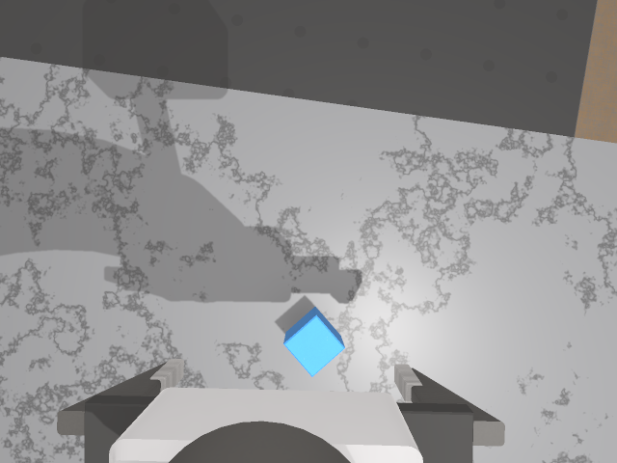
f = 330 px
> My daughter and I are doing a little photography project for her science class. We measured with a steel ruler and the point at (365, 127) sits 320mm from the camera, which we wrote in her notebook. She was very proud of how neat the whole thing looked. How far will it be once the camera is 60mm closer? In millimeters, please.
Going by the figure you gave, it's 260mm.
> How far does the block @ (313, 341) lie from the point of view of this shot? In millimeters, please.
It's 280mm away.
